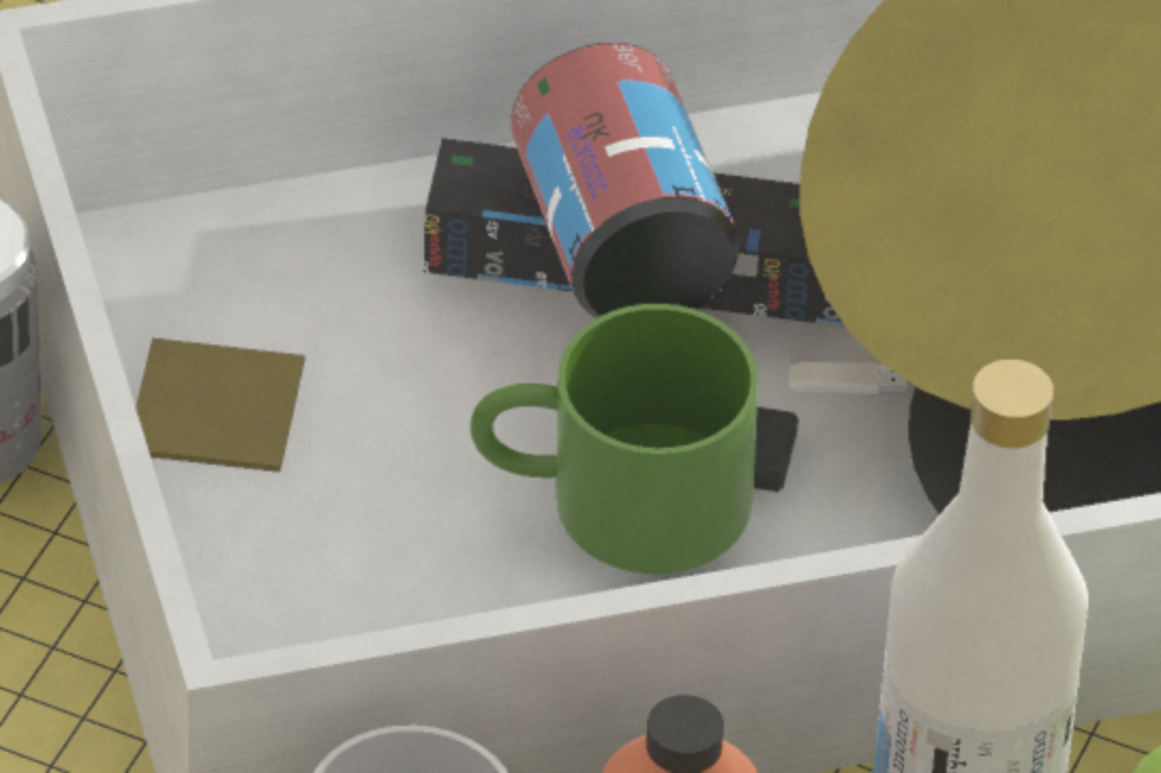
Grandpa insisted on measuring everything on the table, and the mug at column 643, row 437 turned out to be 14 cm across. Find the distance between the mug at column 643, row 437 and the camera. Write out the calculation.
Actual size = 14.0 cm (from the question)
Edges: (561, 518), (740, 339)
Size in pixels = √((740 - 561)² + (518 - 339)²) = 253 px
Focal length ≈ 6870 px
Distance from the camera = focal length × actual size / size in pixels = 6870 × 14.0 / 253 = 380.2 cm
